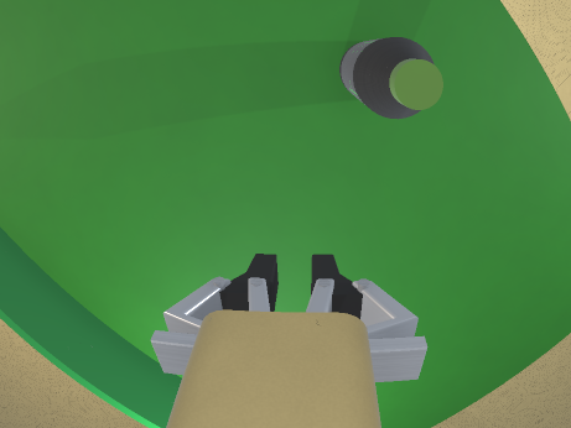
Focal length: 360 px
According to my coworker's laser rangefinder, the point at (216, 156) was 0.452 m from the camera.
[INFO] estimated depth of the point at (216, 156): 0.452 m
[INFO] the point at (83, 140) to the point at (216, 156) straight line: 0.197 m
